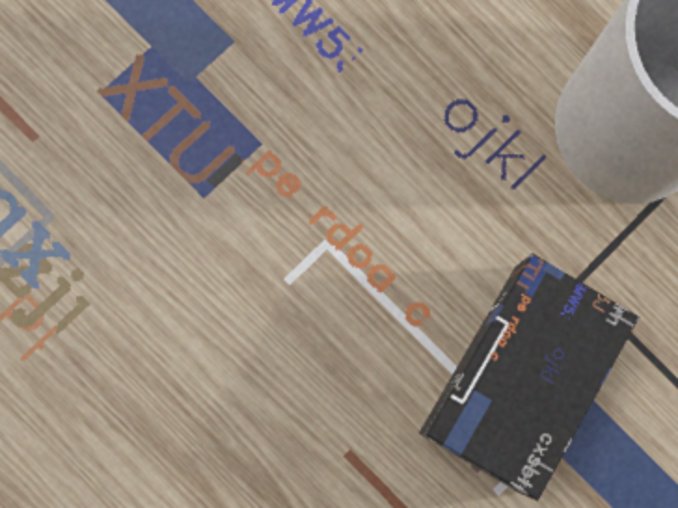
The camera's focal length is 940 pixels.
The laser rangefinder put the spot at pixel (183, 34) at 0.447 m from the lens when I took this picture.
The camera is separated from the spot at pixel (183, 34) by 0.447 m.
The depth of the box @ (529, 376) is 0.38 m.
